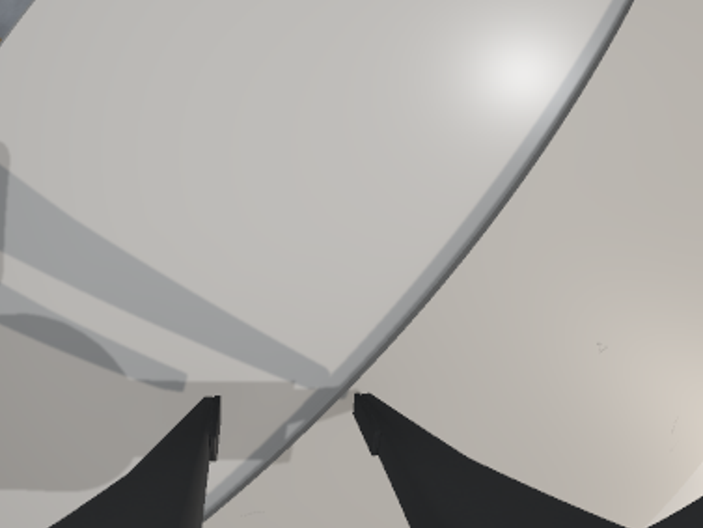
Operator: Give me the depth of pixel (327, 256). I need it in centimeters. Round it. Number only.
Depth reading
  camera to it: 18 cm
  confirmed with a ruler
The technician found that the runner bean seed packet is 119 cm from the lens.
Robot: 18
